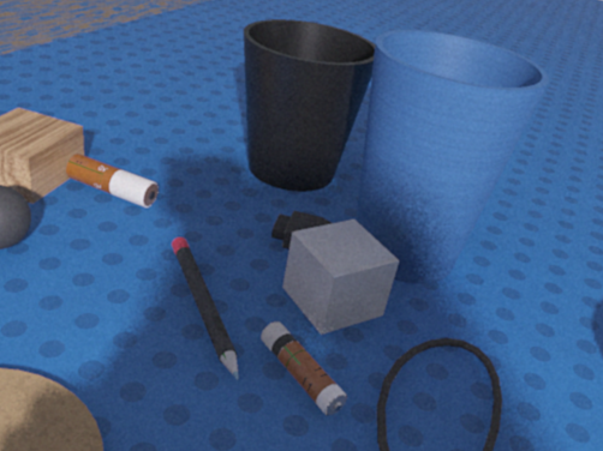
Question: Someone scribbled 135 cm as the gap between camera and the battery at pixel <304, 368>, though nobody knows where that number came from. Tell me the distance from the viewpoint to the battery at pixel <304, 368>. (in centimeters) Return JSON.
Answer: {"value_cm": 24}

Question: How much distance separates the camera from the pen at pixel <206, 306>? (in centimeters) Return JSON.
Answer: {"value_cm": 26}

